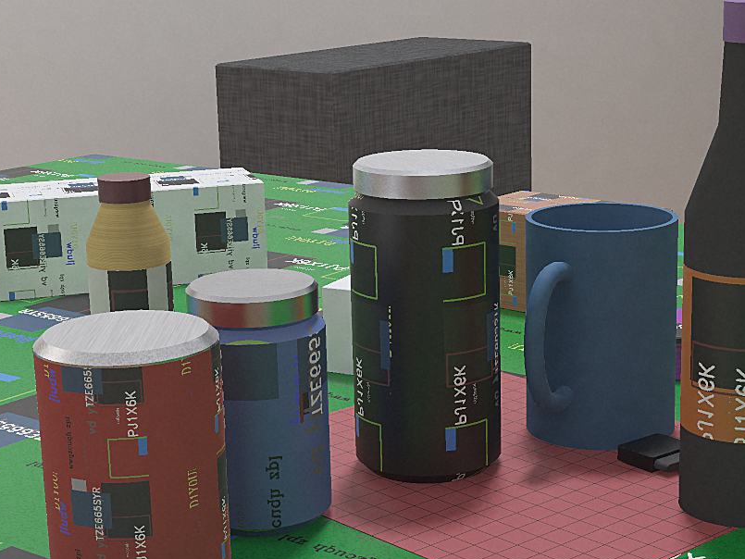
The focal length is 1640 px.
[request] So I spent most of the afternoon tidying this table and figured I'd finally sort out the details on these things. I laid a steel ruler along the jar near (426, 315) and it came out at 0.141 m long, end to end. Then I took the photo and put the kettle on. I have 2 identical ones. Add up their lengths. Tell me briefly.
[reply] That would be 0.282 m.
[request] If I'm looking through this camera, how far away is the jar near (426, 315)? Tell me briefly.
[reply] The camera is separated from the jar near (426, 315) by 0.671 m.
